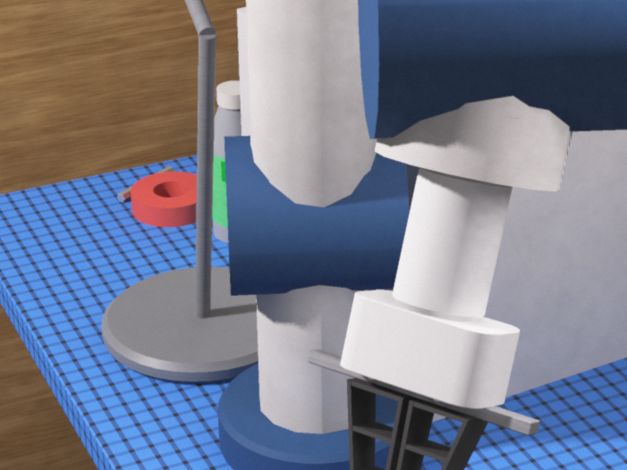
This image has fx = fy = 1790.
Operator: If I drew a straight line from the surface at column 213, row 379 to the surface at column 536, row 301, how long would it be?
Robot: ~0.25m
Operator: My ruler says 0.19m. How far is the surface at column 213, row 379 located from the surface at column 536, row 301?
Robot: 0.19m
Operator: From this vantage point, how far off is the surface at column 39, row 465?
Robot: ~1.64m
